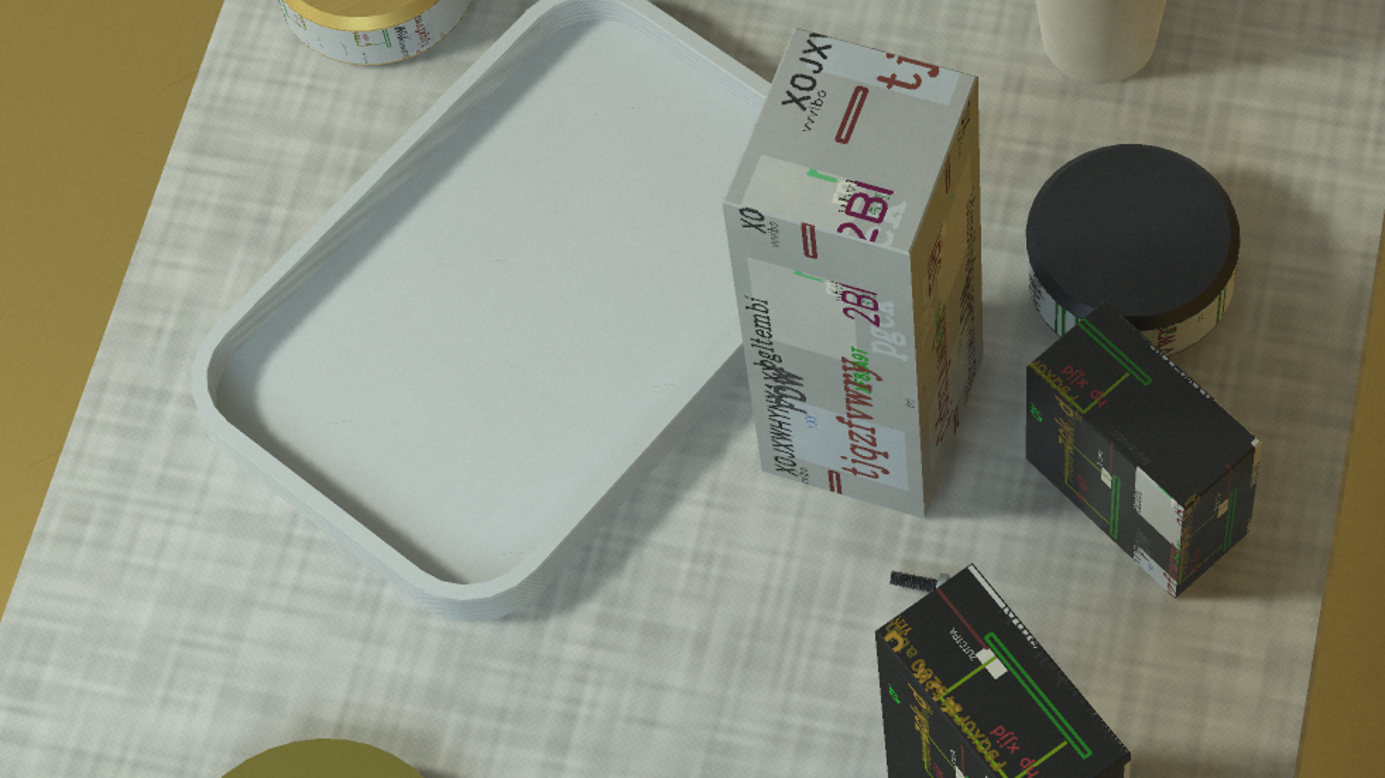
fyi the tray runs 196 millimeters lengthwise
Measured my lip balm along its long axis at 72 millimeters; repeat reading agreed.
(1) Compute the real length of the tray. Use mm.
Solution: 196 millimeters
